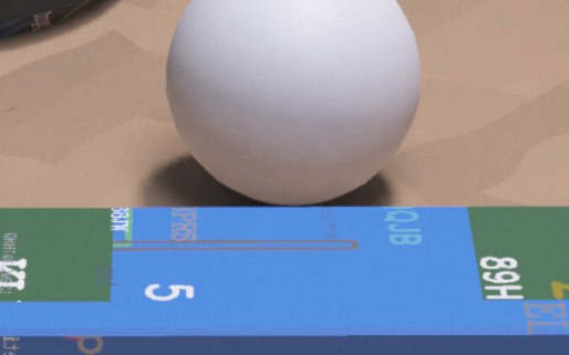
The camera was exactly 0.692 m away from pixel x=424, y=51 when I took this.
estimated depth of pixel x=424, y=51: 0.692 m
